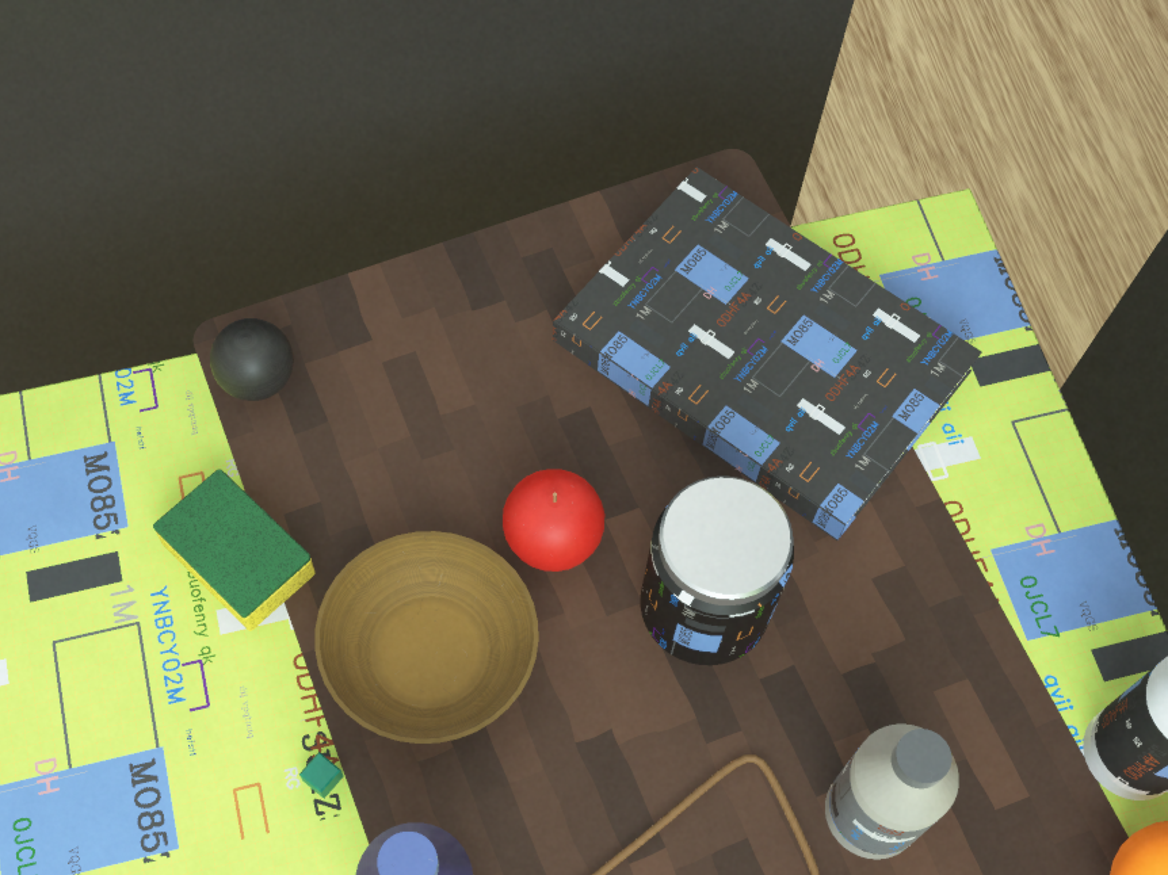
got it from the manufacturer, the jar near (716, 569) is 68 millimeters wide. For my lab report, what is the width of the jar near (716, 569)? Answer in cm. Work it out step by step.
Actual size: about 6.8 cm (as stated)
Answer: 6.8 cm
